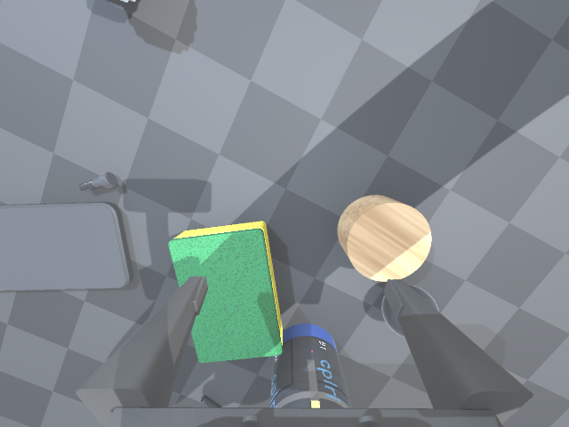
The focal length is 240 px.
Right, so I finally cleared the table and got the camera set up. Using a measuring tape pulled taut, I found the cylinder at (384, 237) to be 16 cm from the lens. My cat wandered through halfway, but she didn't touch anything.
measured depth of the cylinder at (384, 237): 16 cm
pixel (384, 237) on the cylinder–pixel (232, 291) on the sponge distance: 11.6 cm
